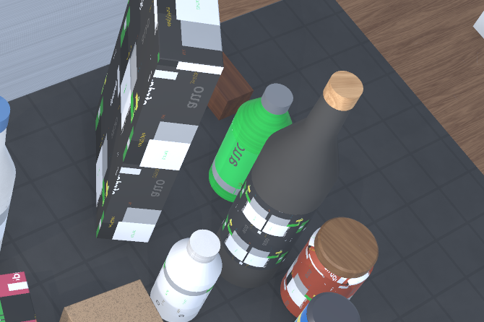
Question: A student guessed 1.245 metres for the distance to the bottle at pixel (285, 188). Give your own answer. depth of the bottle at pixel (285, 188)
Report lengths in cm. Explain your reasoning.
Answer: True span ≈ 7.4 cm
Edge pixels: (257, 156), (324, 199)
Apparent span = √((324 - 257)² + (199 - 156)²) = 80 px
Focal length ≈ 1060 px
Distance = focal length · true span / apparent span = 1060 · 7.4 / 80 = 98.0 cm
